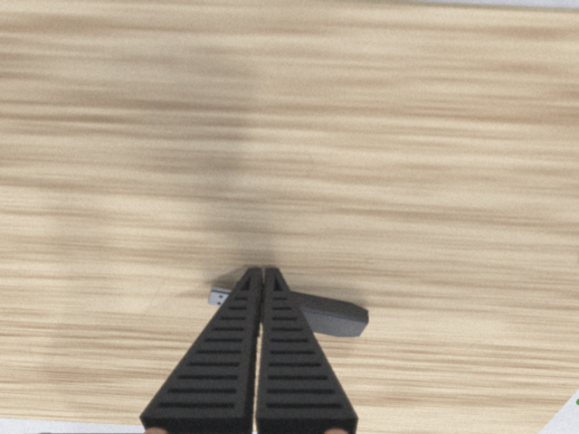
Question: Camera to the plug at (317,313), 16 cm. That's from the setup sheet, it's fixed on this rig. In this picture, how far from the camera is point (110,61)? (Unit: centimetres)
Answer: 10.9 cm.

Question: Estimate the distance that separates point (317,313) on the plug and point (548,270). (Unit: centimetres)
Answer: 6.7 cm.

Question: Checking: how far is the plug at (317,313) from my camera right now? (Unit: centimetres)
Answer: 16 cm.

